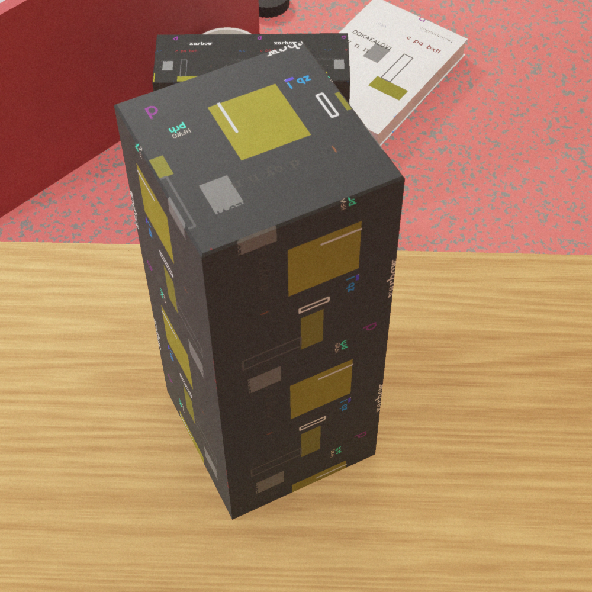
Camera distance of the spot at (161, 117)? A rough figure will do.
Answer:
37 centimeters
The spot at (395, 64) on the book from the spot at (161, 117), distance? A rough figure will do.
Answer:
87 centimeters
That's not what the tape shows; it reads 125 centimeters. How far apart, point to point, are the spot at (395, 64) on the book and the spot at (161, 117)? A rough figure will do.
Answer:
125 centimeters
